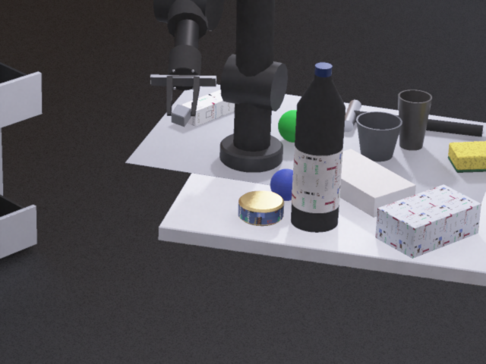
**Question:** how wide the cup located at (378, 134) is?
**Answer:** about 8 cm

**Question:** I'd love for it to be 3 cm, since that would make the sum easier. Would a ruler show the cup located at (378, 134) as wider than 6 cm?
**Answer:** yes

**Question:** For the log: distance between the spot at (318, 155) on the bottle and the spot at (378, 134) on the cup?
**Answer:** about 34 cm

